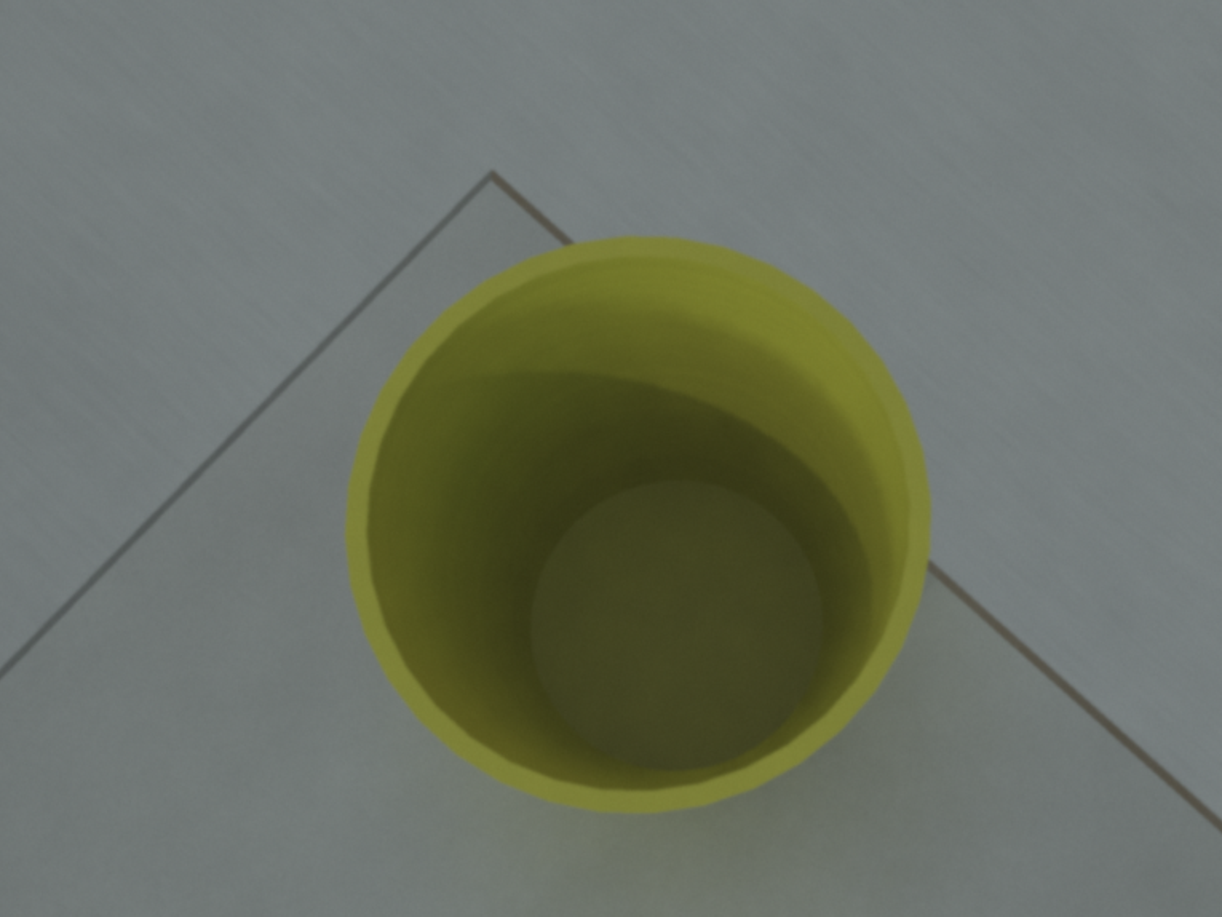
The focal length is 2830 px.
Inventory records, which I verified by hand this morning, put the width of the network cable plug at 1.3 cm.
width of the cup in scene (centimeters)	8.1
